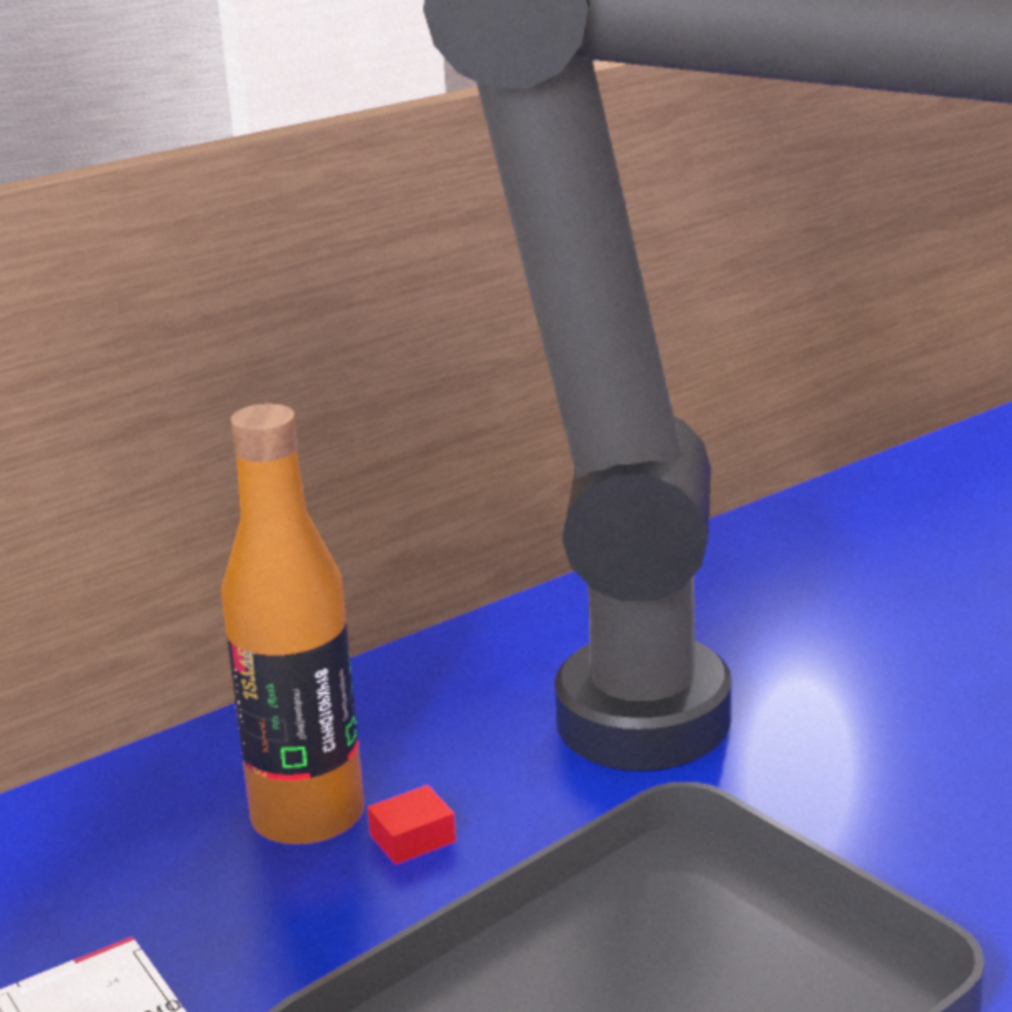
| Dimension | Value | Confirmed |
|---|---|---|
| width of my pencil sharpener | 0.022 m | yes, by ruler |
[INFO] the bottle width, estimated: 0.058 m
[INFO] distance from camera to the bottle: 0.965 m
